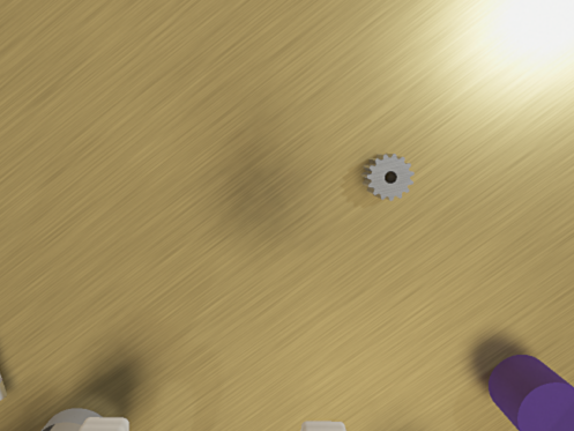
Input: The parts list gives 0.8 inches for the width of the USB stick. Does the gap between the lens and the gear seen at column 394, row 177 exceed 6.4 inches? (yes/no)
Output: Yes.
